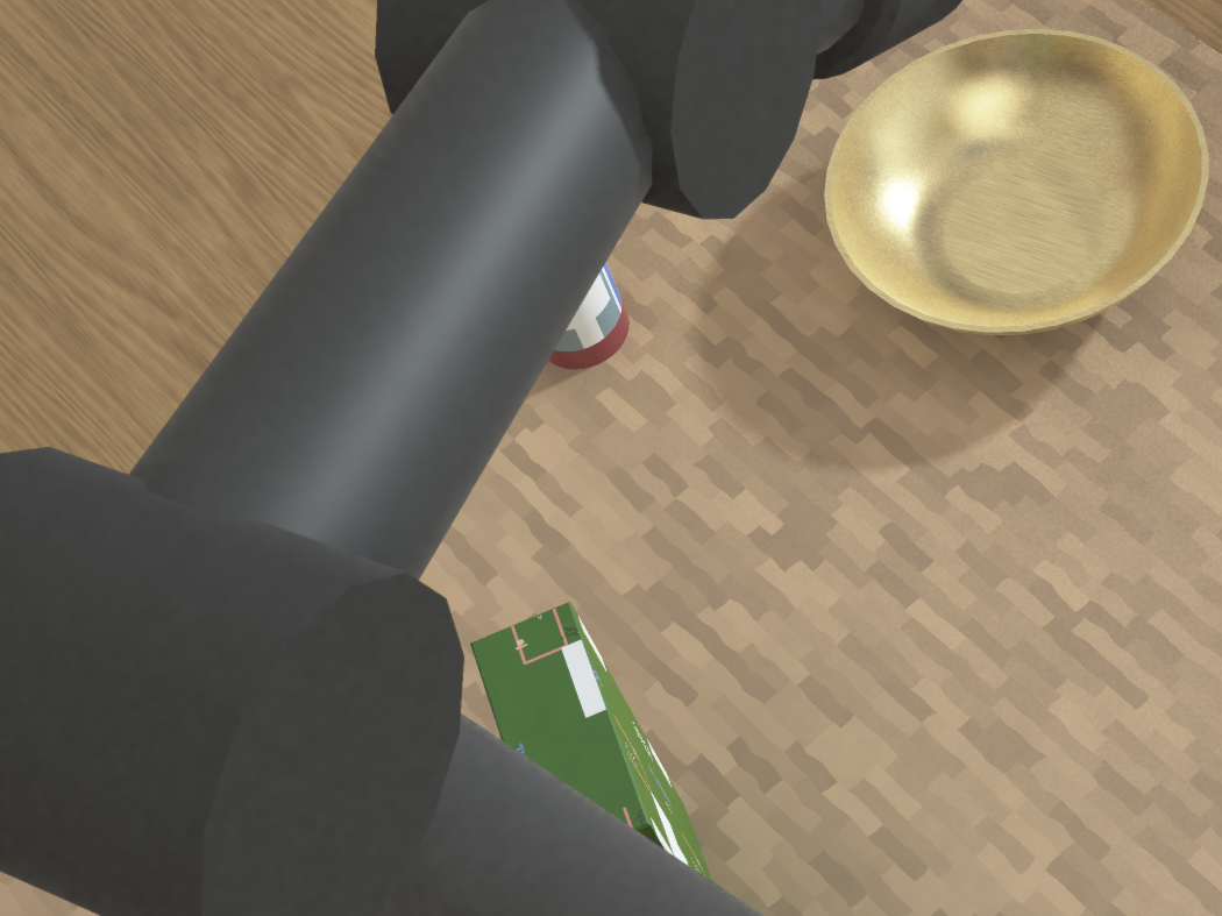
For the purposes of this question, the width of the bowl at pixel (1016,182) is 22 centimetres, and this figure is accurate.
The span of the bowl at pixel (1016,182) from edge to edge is 22 centimetres.
